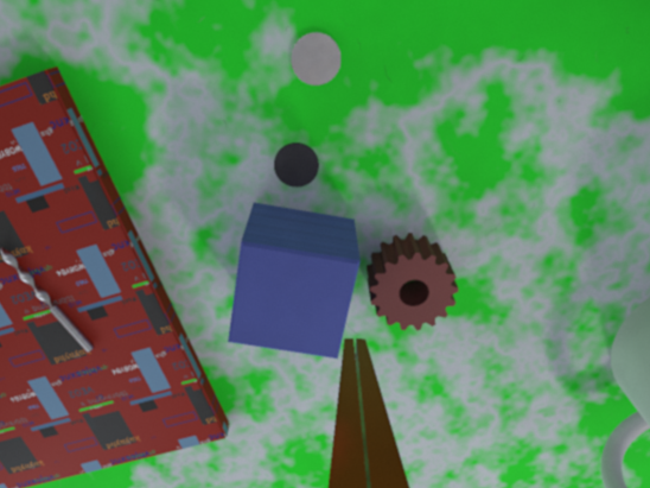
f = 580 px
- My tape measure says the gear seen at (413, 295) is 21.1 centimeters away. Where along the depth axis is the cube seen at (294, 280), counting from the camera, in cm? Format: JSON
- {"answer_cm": 17.8}
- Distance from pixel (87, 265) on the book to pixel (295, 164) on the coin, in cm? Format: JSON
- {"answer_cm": 8.4}
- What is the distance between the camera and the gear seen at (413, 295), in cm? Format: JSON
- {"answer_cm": 21.1}
